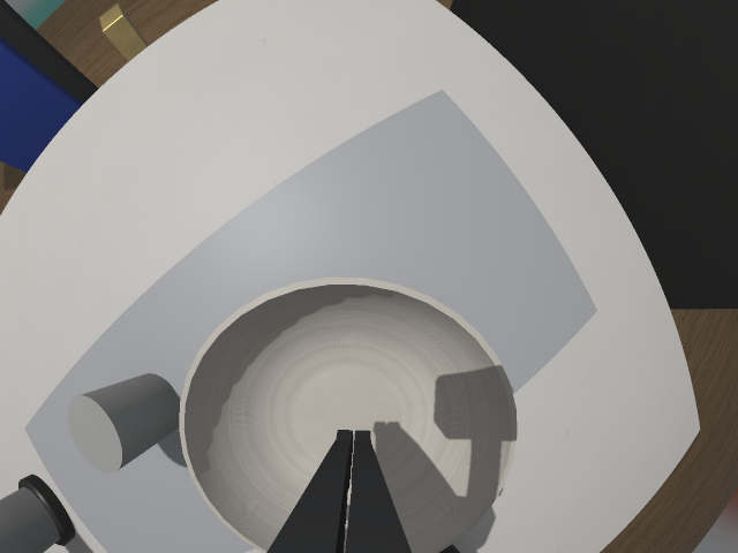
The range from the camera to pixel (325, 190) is 190 mm.
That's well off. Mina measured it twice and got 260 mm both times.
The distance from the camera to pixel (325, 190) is 260 mm.
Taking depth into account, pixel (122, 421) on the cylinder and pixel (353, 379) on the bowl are 184 mm apart.
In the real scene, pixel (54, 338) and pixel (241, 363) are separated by 283 mm, point to point.
